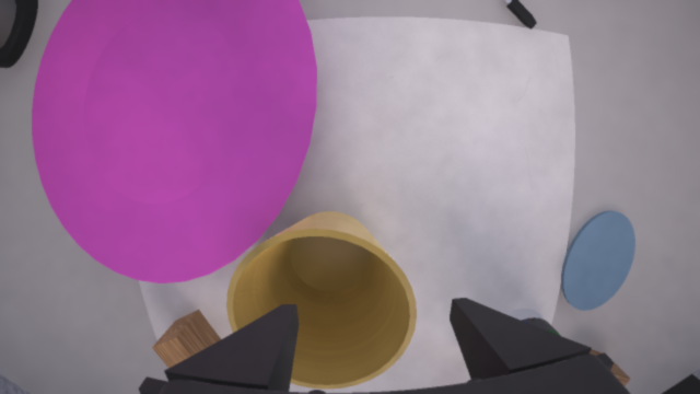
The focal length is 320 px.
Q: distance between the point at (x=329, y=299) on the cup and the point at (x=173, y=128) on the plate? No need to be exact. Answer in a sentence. I get 0.16 m.
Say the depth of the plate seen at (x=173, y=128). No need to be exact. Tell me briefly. About 0.19 m from the camera.
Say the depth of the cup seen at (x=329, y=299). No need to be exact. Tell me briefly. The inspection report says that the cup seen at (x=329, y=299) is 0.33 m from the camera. Depth: 0.33 m.
